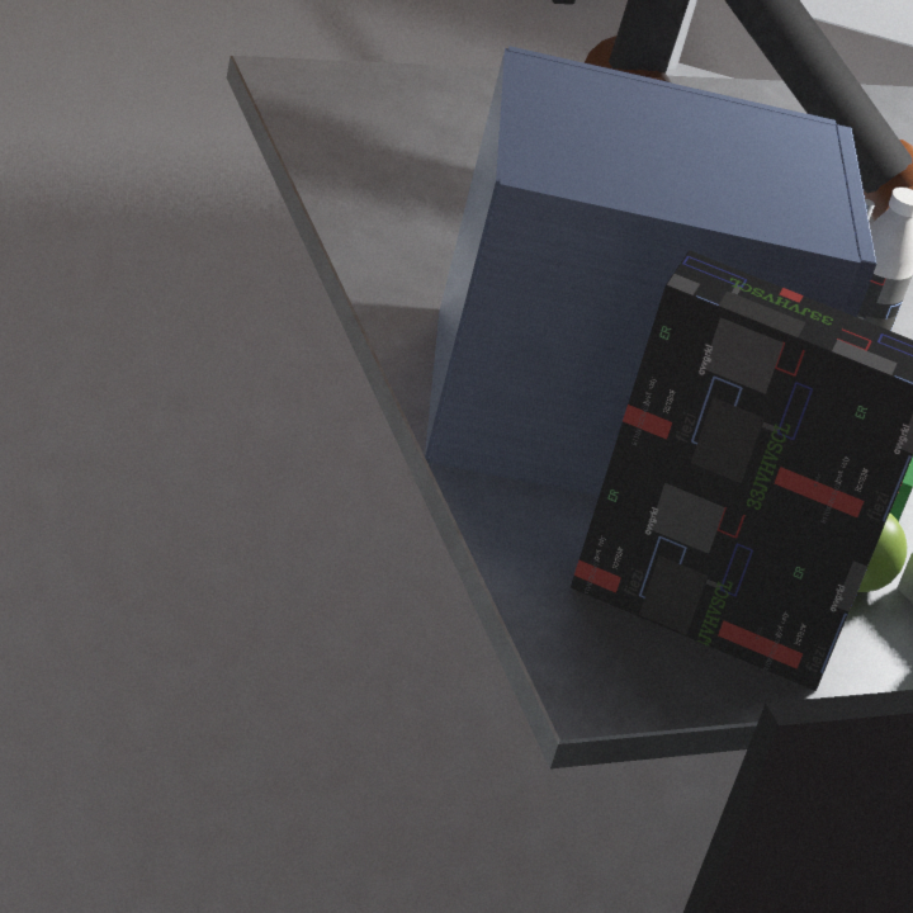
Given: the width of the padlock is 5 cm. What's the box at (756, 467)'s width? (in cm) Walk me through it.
Depth ≈ 175.2 cm
Endpoints: (624, 417), (884, 523)
Size in the image = sqrt((884 - 624)^2 + (523 - 417)^2) = 281 px
Focal length ≈ 2320 px
Physical size = depth * size in the image / focal length = 175.2 * 281 / 2320 = 21.2 cm
